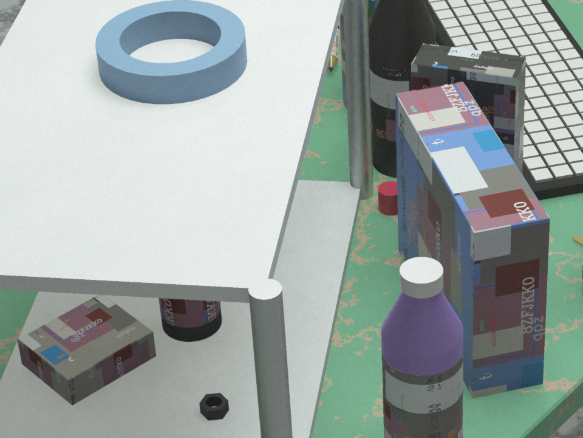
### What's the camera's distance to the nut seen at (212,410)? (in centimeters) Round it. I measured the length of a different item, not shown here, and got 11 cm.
133 cm

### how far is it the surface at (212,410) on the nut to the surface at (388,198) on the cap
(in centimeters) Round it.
31 cm

